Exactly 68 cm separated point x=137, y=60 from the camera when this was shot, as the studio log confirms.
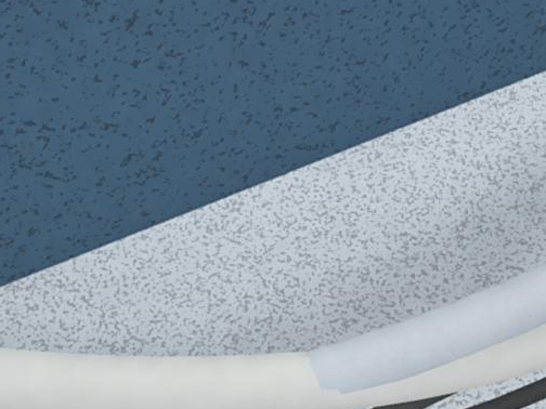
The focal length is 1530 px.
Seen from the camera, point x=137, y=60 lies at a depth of 68 cm.
